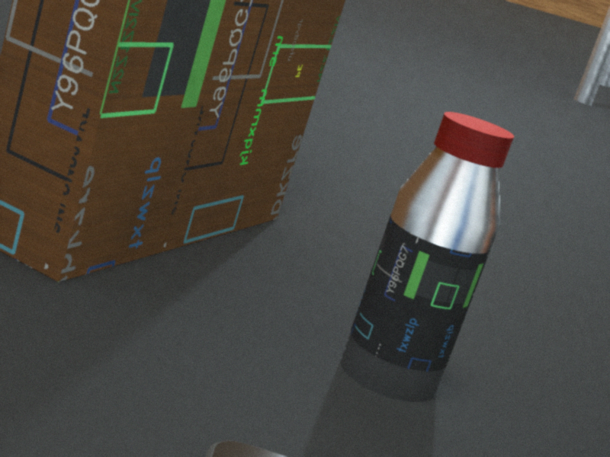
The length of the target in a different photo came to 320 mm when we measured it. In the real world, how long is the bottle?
122 mm

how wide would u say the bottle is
44 mm

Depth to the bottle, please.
445 mm

